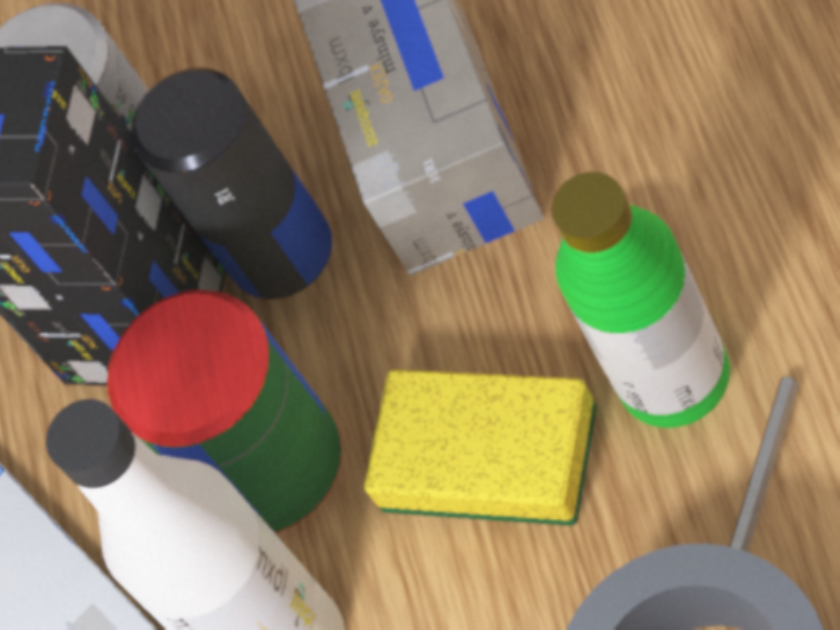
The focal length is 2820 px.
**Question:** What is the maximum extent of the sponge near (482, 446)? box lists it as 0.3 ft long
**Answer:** 0.3 ft

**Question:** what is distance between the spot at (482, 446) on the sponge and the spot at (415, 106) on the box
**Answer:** ~0.5 ft

